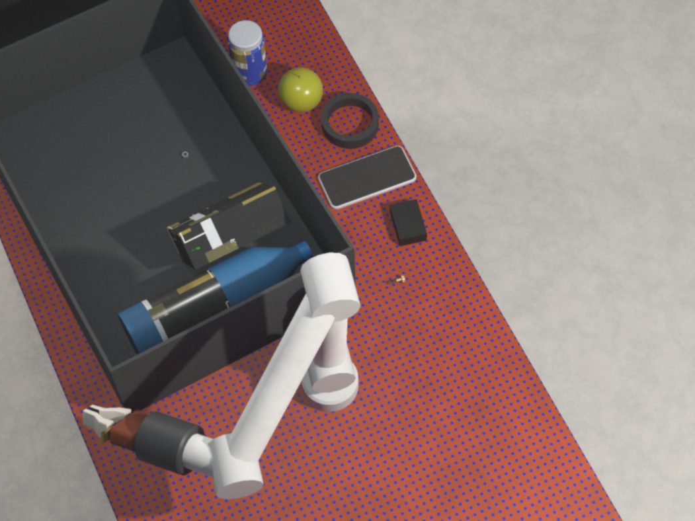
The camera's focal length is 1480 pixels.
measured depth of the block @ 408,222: 7.8 feet.
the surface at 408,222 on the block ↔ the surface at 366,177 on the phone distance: 0.4 feet.
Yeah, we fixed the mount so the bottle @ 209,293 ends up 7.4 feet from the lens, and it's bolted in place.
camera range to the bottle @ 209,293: 7.4 feet.
